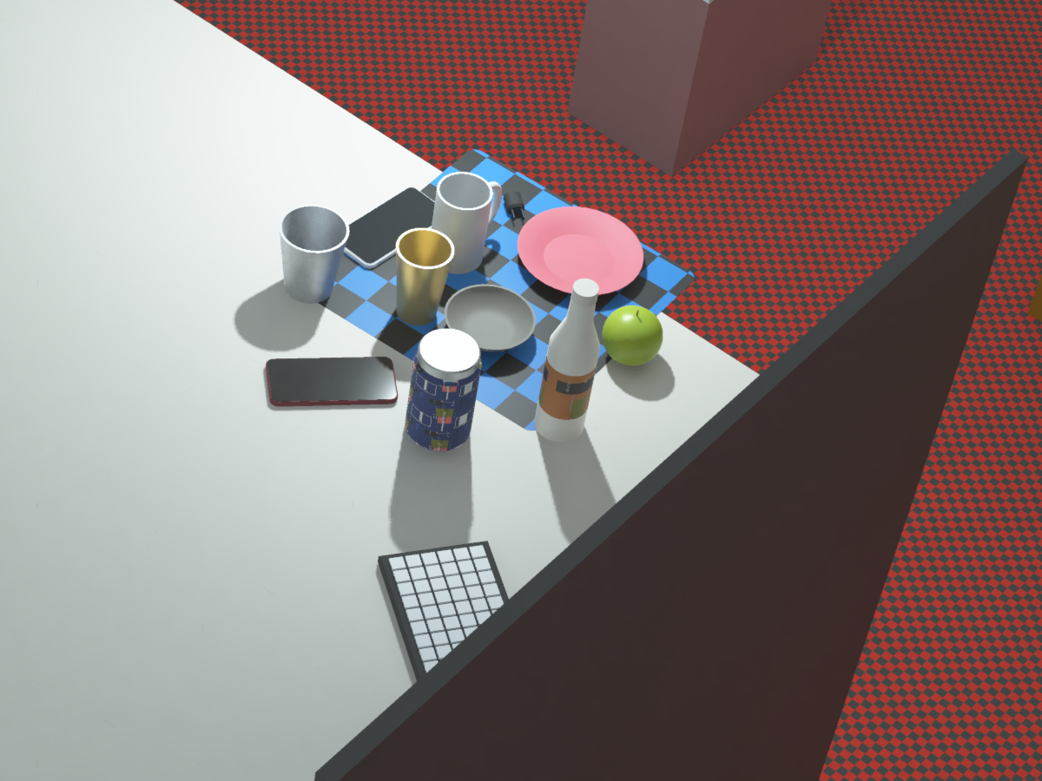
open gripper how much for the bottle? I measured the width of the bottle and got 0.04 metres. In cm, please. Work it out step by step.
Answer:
Actual span = 4.0 cm (your figure)
Answer: 4.0 cm
